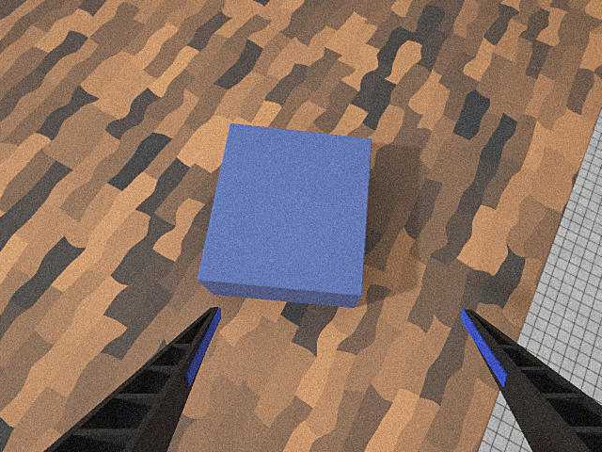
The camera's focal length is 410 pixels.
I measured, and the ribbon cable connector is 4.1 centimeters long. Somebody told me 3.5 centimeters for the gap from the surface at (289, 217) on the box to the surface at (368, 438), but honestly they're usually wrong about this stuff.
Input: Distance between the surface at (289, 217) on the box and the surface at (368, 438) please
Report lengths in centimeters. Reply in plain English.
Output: It's about 16.7 centimeters.
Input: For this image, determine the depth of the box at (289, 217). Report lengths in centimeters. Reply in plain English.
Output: Roughly 29.5 centimeters from the viewpoint.
